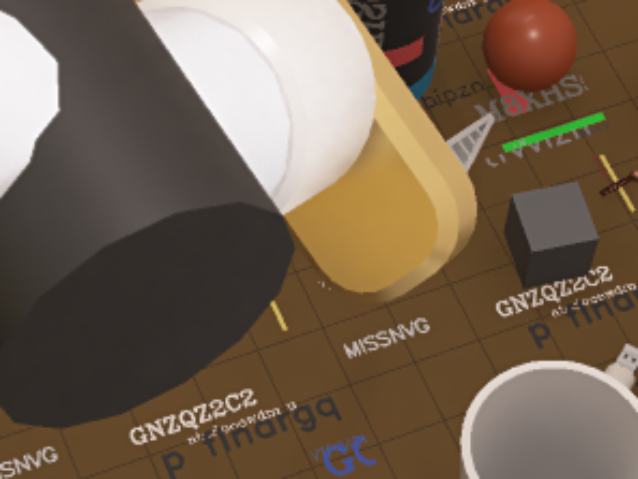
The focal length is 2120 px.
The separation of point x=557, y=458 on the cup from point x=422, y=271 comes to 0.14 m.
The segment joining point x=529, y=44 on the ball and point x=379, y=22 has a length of 0.07 m.
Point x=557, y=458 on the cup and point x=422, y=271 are 0.14 m apart.
